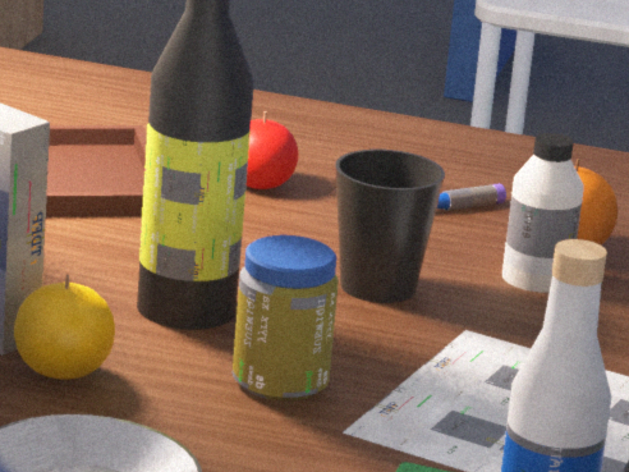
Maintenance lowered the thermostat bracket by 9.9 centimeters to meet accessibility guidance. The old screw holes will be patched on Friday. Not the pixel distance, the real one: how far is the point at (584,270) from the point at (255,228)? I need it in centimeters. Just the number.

64

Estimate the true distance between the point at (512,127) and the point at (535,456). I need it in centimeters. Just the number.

258

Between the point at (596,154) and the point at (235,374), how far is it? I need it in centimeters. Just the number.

62

